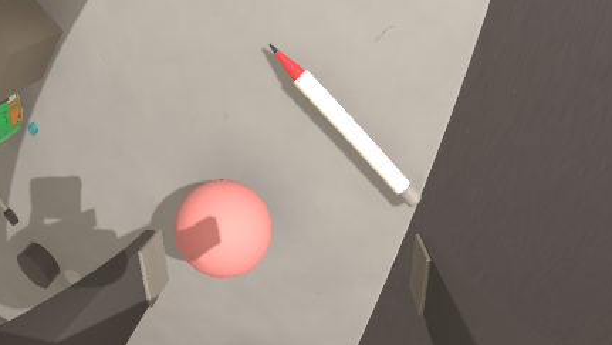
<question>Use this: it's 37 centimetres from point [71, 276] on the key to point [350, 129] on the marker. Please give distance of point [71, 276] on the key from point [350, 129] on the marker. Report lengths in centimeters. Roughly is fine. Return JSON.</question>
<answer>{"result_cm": 37}</answer>
